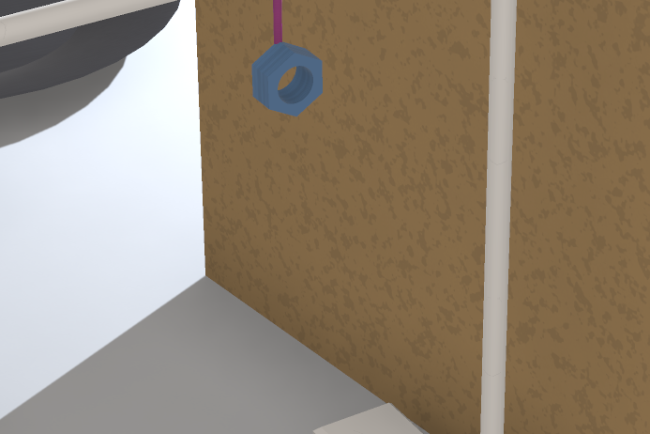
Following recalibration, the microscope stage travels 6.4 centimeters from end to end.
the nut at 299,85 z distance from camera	67.1 centimeters
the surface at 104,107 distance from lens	105.8 centimeters
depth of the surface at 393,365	86.5 centimeters
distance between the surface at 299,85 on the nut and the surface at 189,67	42.1 centimeters
